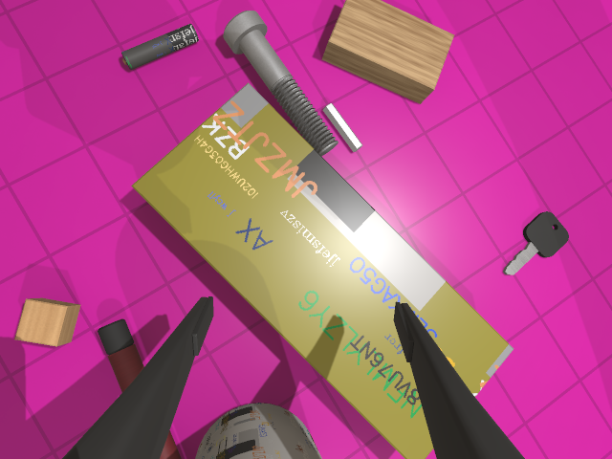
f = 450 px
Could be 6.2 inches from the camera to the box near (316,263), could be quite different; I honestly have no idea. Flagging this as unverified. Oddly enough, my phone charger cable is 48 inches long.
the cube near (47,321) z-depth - 8.7 inches
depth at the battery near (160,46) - 10.1 inches
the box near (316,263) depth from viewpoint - 9.1 inches
